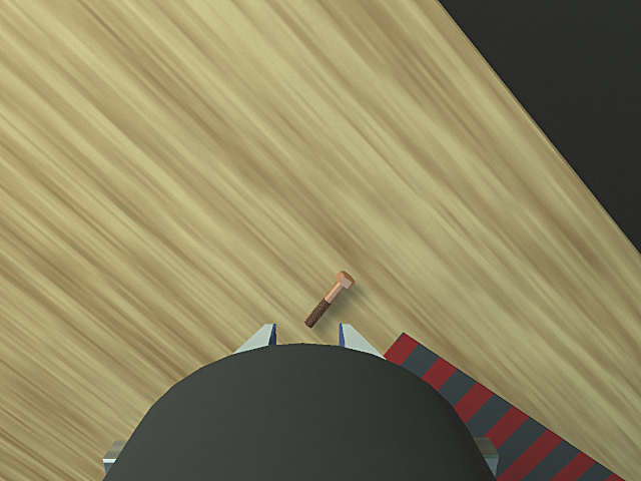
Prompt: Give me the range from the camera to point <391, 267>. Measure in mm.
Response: The distance between the lens and point <391, 267> is 190 mm.

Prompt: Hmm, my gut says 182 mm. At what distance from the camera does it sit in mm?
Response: In camera coordinates, point <391, 267> has a depth of 190 mm.

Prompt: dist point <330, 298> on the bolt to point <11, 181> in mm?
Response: Measured point to point, point <330, 298> on the bolt and point <11, 181> are 177 mm apart.

